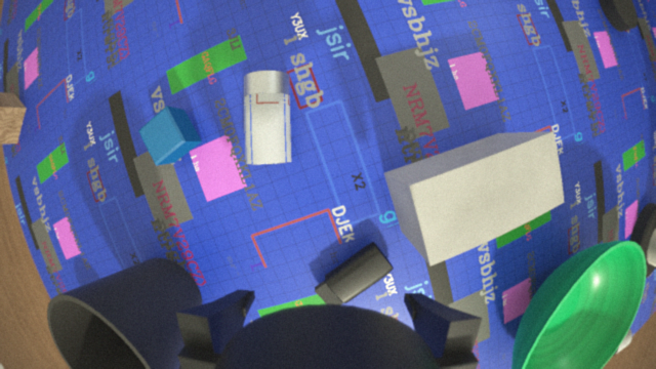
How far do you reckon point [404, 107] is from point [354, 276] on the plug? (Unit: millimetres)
108 millimeters.
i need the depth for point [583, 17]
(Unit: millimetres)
154 millimeters.
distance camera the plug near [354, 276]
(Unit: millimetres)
166 millimeters.
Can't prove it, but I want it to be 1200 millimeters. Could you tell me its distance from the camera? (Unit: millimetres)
166 millimeters.
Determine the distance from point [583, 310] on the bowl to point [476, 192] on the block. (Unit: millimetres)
234 millimeters.
